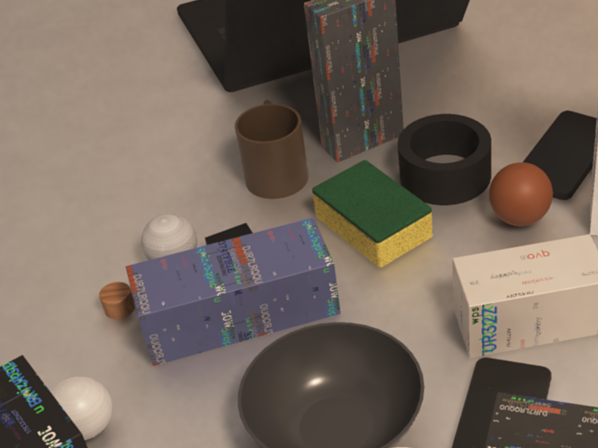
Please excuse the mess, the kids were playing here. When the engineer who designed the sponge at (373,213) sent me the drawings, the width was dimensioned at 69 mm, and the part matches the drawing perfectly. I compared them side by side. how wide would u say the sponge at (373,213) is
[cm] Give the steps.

True size ≈ 6.9 cm (given)
There's nothing to calculate: the width is 6.9 cm.
